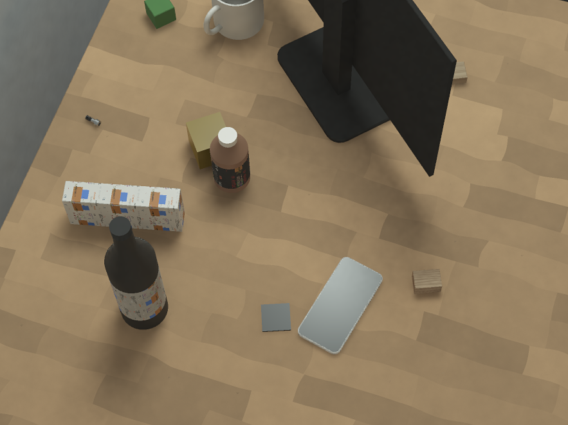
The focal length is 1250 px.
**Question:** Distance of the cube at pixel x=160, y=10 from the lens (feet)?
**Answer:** about 7.2 feet

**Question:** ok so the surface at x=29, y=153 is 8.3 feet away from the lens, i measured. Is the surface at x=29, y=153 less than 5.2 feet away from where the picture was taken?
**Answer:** nope

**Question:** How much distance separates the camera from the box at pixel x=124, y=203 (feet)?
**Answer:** about 6.5 feet

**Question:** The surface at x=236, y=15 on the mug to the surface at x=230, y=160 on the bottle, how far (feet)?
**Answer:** about 1 foot

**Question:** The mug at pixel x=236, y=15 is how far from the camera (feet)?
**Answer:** about 7 feet

